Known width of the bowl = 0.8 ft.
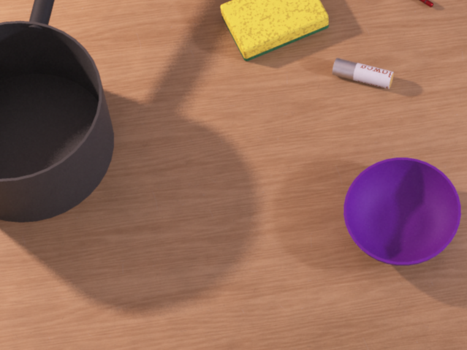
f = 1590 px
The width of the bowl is 0.8 ft.
